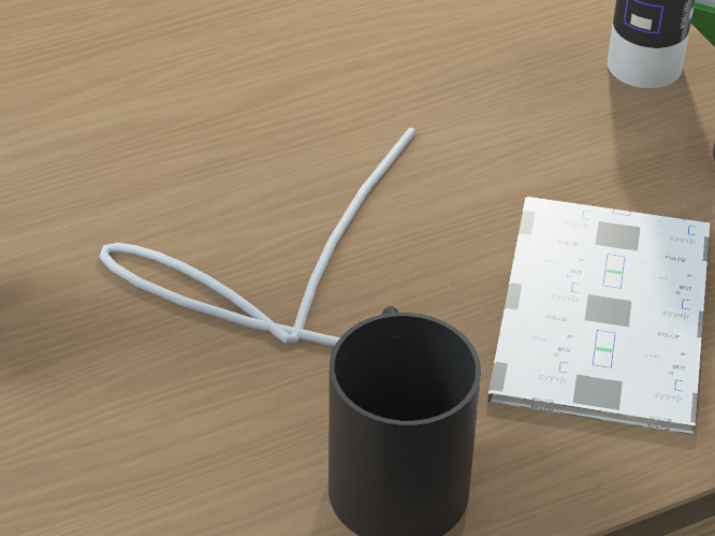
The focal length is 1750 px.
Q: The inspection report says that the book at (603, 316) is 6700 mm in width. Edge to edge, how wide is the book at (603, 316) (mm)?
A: I think there's been a mix-up: it looks like 132 mm, not 6700 mm.
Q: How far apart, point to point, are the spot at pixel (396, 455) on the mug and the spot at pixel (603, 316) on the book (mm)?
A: Estimated: 250 mm.
